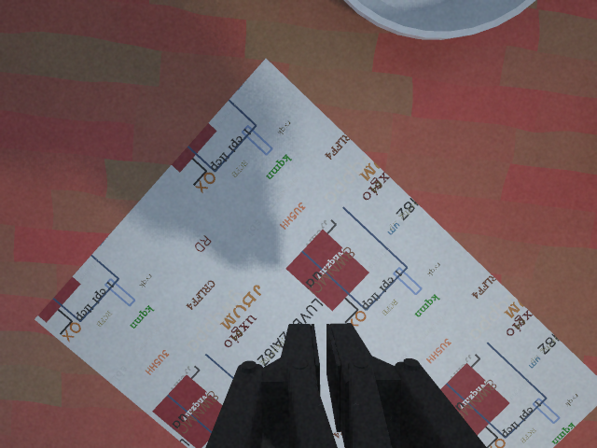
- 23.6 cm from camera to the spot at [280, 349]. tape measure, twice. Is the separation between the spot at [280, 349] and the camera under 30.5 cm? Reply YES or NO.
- YES
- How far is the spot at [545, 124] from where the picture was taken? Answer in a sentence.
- The camera is 22.4 cm from the spot at [545, 124].
